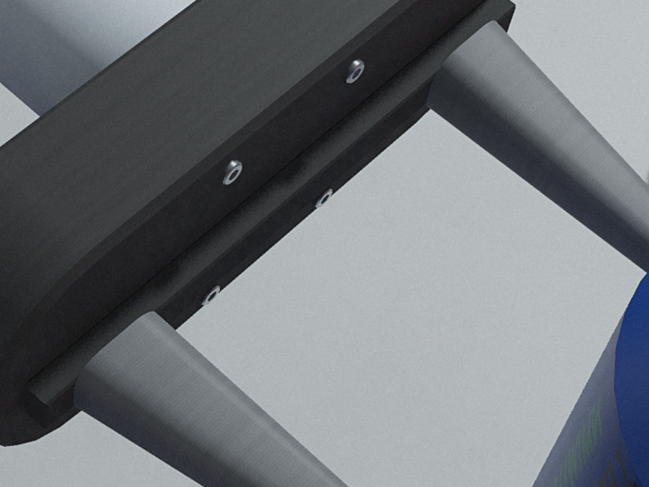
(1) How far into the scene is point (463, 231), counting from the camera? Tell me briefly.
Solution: Measured from the camera, point (463, 231) is 606 millimeters away.
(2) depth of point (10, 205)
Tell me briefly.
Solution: Point (10, 205) sits 333 millimeters from the camera.
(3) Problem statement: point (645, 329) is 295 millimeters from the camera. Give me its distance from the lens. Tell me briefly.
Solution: Measured from the camera, point (645, 329) is 295 millimeters away.
